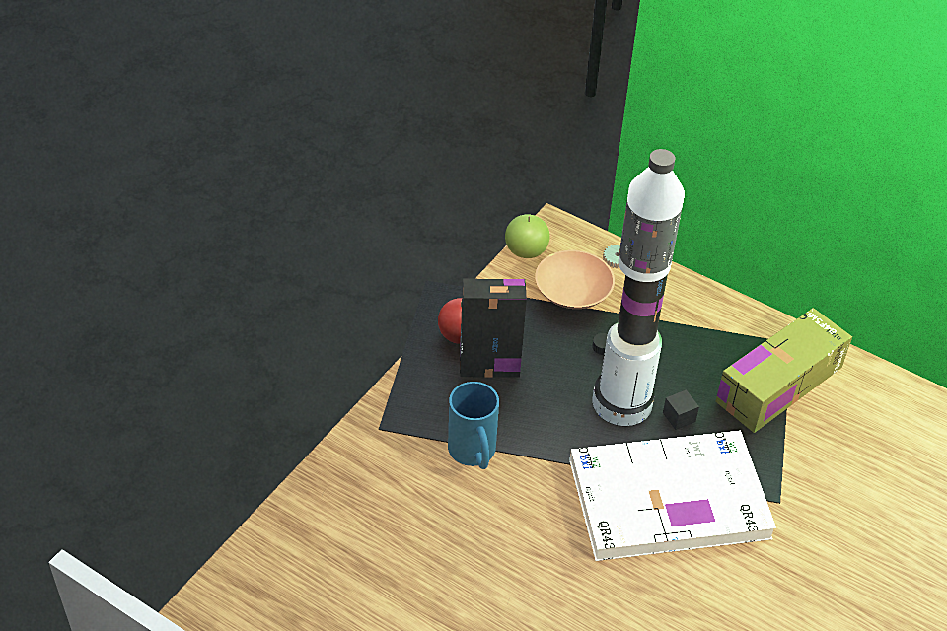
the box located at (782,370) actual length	0.2 m
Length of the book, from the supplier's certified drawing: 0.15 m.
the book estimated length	0.15 m
